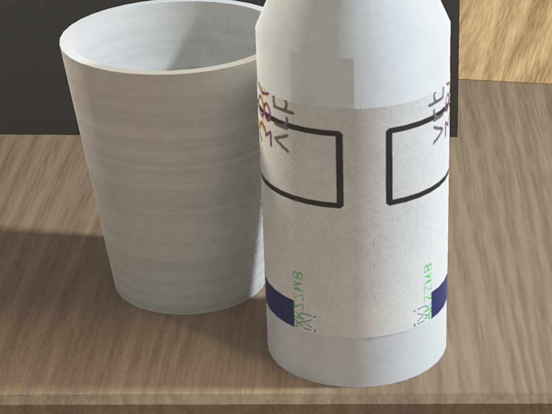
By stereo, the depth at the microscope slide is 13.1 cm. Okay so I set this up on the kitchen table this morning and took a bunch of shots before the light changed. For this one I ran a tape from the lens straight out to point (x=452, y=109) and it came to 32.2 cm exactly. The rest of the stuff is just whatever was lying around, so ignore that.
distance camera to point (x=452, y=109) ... 32.2 cm
